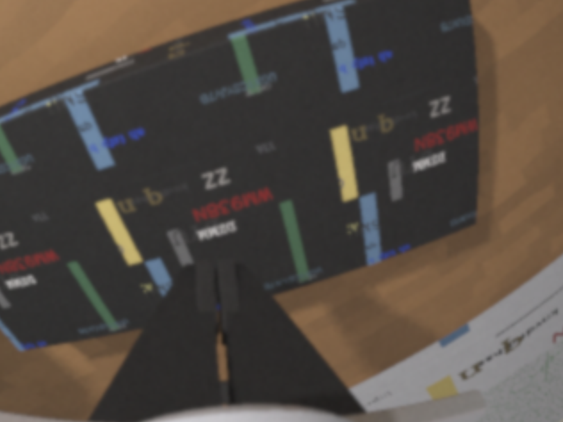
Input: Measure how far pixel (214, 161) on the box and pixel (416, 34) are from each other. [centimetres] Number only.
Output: 7.6
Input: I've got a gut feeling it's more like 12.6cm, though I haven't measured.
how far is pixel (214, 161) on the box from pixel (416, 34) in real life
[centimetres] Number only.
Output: 7.6
